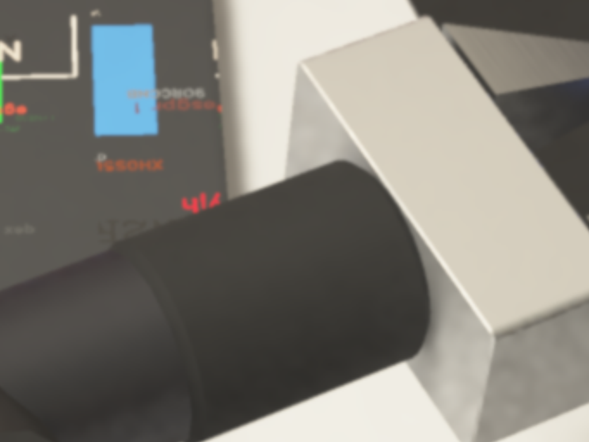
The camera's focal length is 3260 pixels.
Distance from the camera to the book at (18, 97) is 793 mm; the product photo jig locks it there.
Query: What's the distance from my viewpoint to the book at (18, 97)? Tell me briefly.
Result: According to the information above, 793 mm.
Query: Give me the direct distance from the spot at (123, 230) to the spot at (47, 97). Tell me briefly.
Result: Straight line: 51 mm.
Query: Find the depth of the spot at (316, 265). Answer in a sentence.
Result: That's 566 mm.
